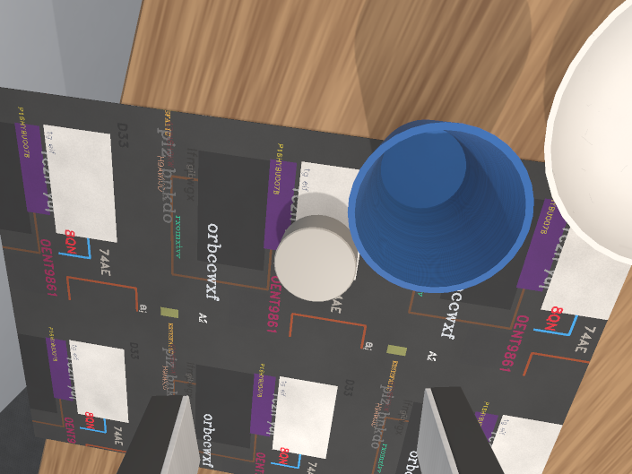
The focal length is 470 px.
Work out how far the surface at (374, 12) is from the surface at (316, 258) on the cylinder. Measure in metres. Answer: Estimated: 0.132 m.
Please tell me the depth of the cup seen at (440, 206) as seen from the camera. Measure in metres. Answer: 0.262 m.
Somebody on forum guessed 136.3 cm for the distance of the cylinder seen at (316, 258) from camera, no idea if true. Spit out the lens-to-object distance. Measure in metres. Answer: The cylinder seen at (316, 258) sits about 0.268 m away.
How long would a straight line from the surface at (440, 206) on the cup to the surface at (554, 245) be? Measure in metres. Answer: Roughly 0.072 m in a straight line.
